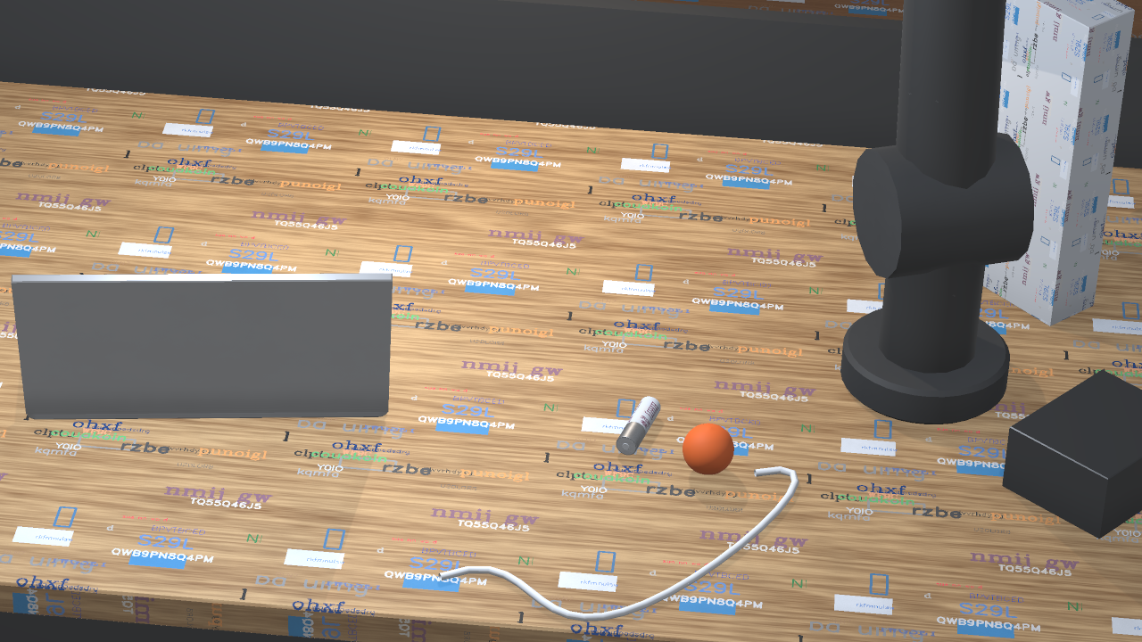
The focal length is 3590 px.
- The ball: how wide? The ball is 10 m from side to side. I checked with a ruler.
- About 0.04 m, going by the photo. Is 10 m a typo?
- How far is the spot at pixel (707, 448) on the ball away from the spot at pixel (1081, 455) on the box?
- Approximately 0.3 m.
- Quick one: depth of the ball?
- Approximately 2.95 m.
